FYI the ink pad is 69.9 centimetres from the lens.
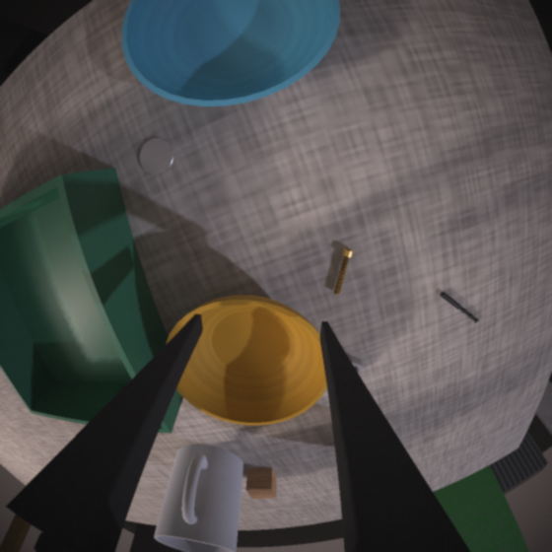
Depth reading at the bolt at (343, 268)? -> Around 16.6 centimetres.
